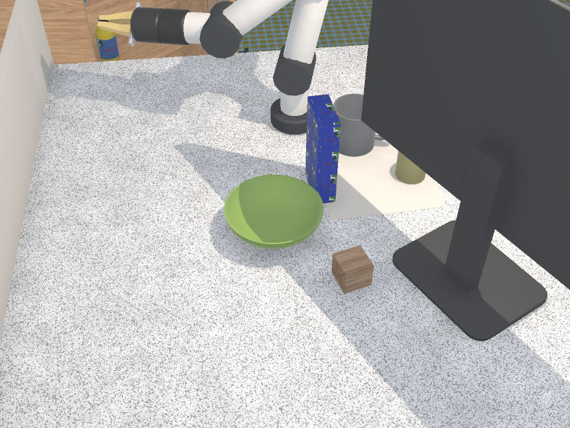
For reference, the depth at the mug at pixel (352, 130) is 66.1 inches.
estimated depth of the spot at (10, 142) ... 60.3 inches
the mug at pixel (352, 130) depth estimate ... 66.1 inches
